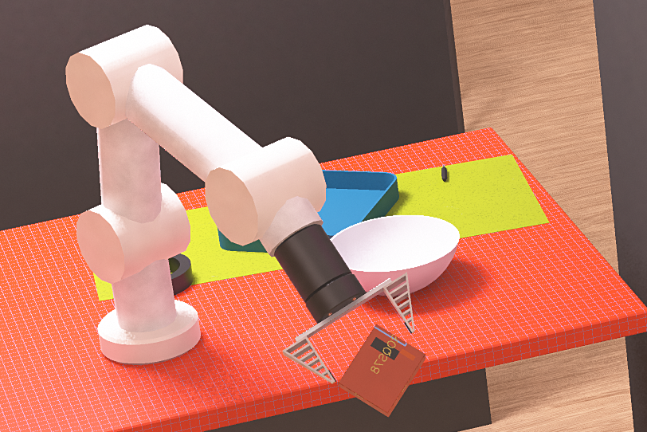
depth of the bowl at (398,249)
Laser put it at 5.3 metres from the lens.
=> 5.3 metres
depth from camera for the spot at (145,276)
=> 5.06 metres
